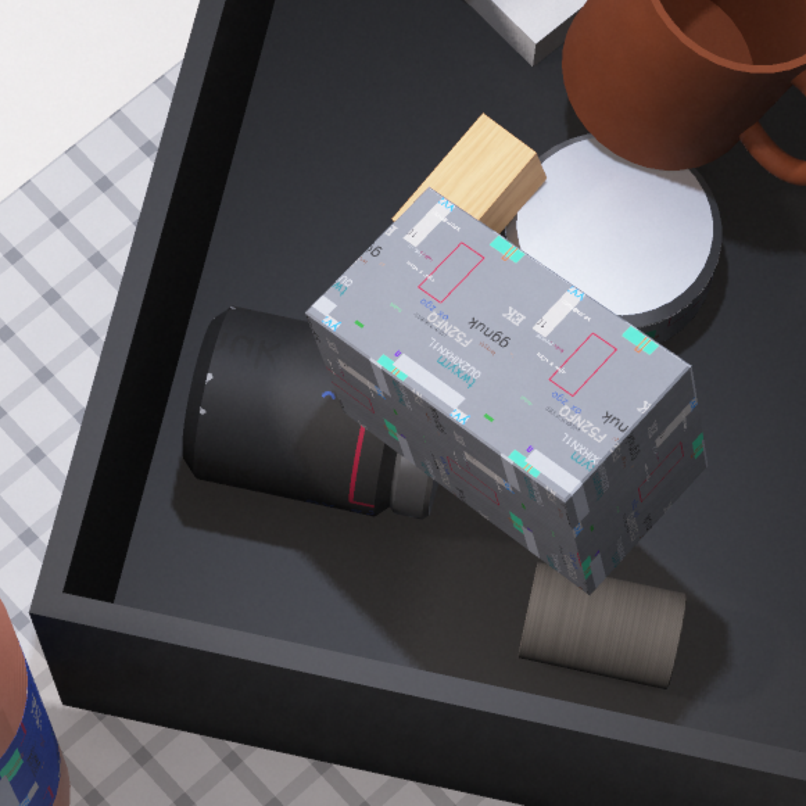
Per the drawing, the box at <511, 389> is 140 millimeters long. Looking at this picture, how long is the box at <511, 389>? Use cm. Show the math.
Actual size = 14.0 cm (your figure)
So the length is 14.0 cm.
